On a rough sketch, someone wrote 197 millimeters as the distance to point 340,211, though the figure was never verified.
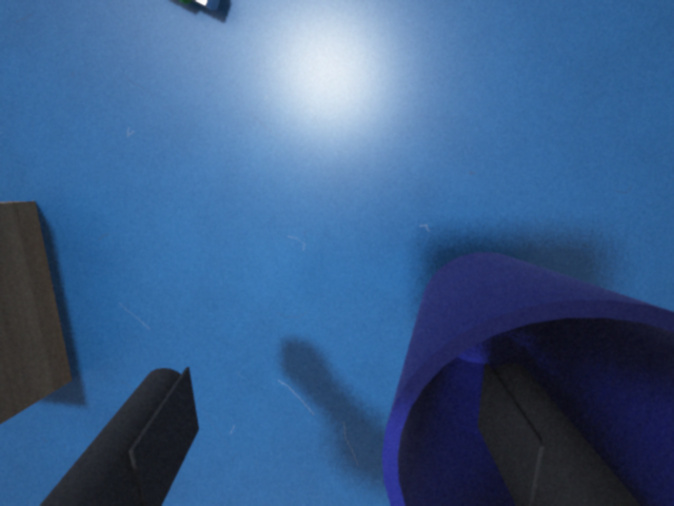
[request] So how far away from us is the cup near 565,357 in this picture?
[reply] Roughly 121 millimeters
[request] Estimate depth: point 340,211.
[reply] Roughly 147 millimeters
